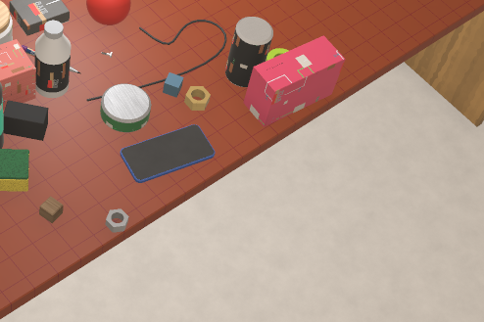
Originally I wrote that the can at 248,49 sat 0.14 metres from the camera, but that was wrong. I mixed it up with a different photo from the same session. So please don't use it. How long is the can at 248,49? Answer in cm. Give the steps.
Depth ≈ 177.6 cm
Endpoints: (240, 86), (257, 18)
Apparent span = √((257 - 240)² + (86 - 18)²) = 70 px
Focal length ≈ 1010 px
Real span = depth × apparent span / focal length = 177.6 × 70 / 1010 = 12.3 cm
